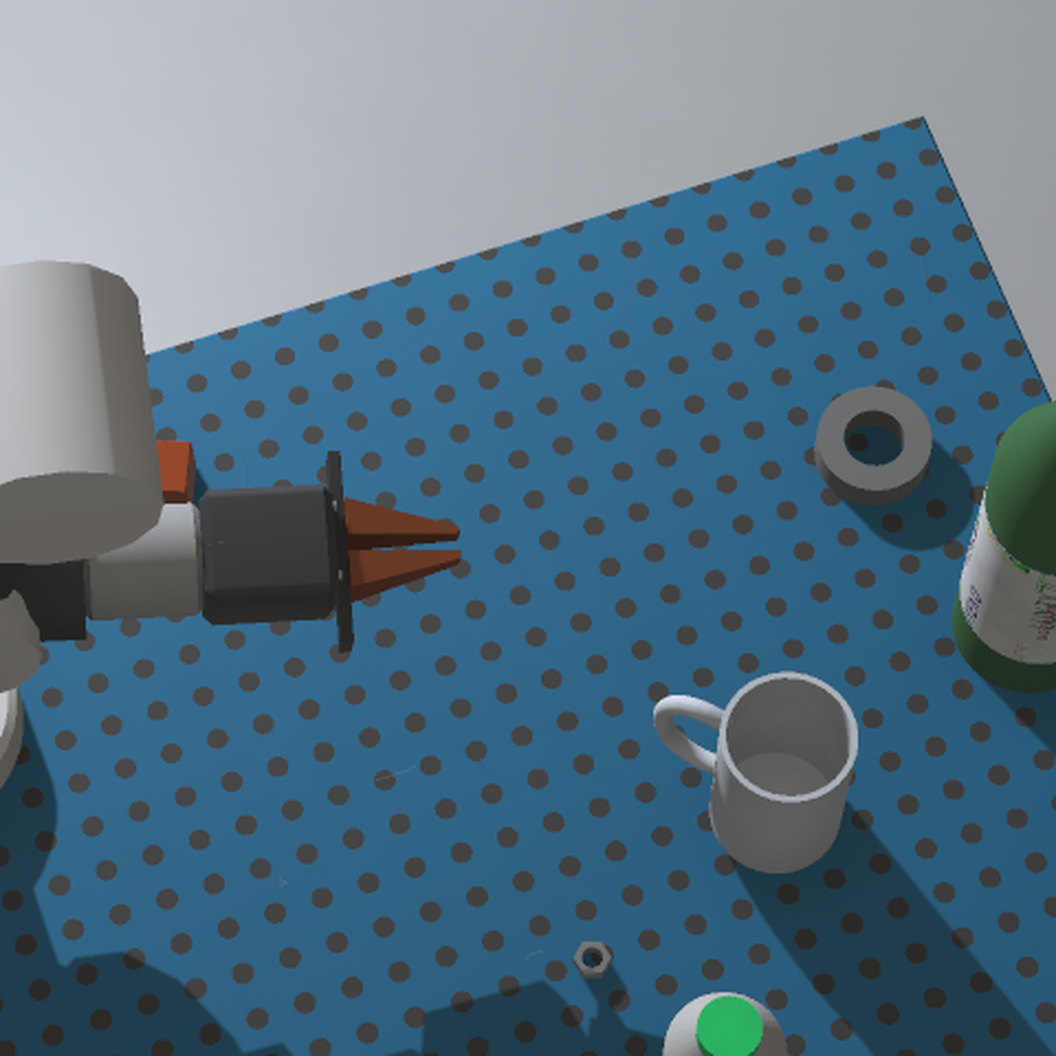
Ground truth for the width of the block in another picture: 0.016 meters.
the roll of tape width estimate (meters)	0.06
